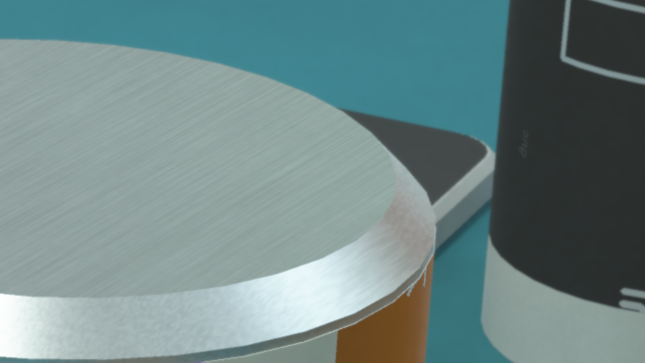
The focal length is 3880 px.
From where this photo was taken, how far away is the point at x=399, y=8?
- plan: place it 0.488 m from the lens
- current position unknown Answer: 0.752 m
